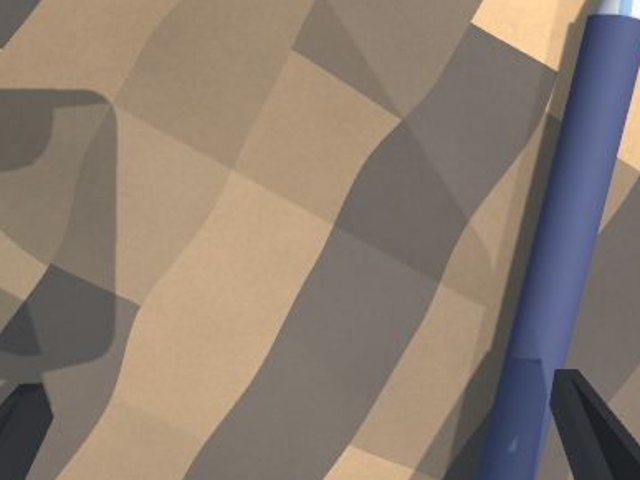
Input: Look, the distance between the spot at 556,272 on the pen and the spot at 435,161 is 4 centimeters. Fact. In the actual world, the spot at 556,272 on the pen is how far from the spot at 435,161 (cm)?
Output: 4 centimeters
